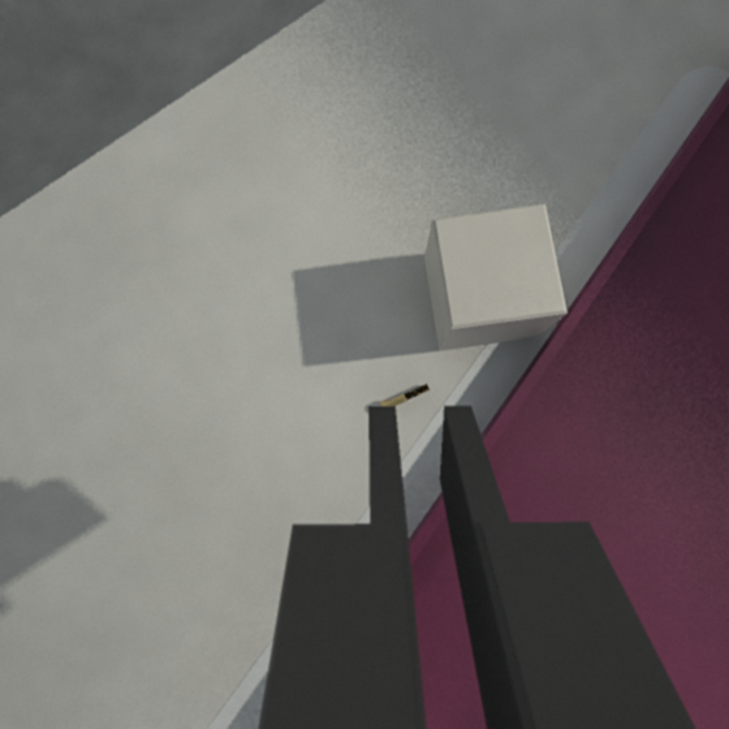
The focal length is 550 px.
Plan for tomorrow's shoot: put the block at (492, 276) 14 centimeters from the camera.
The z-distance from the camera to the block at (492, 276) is 17 centimeters.
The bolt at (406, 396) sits 19 centimeters from the camera.
